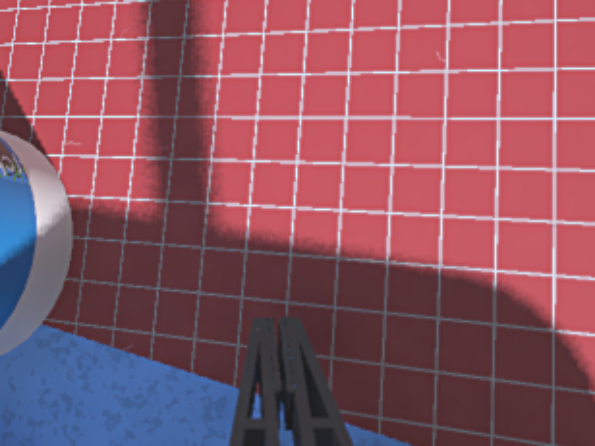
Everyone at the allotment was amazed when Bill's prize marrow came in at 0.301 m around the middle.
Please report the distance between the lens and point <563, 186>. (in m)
0.126
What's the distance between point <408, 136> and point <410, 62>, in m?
0.017
